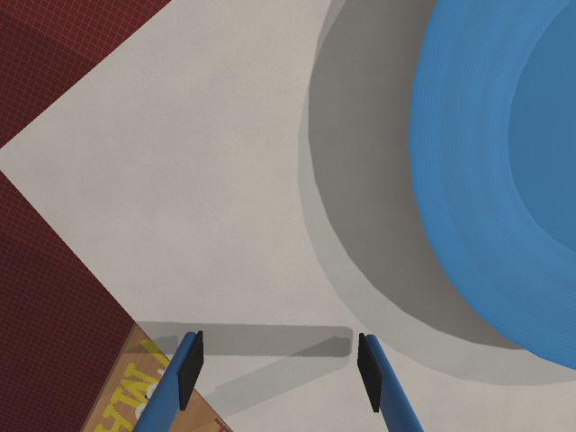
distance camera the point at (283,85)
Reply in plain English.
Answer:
The camera is separated from the point at (283,85) by 0.129 m.
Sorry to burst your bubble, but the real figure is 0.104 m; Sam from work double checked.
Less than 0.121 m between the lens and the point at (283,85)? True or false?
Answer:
true
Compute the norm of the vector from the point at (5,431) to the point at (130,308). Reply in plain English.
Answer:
A string stretched from the point at (5,431) to the point at (130,308) would measure 1.019 m.
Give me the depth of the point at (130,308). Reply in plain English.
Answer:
In camera coordinates, the point at (130,308) has a depth of 0.121 m.
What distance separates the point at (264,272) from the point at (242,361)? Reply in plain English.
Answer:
The straight-line distance between the point at (264,272) and the point at (242,361) is 0.039 m.
